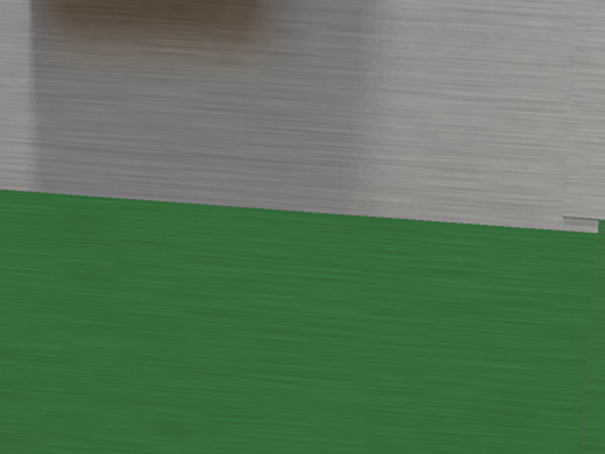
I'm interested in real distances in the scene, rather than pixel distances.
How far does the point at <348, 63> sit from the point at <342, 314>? I get 6 centimetres.
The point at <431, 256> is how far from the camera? Estimated at 62 centimetres.
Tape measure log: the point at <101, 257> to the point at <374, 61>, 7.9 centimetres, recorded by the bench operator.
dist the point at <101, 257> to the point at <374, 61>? No need to estimate: it's 7.9 centimetres.
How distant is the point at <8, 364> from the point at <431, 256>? I get 12.2 centimetres.
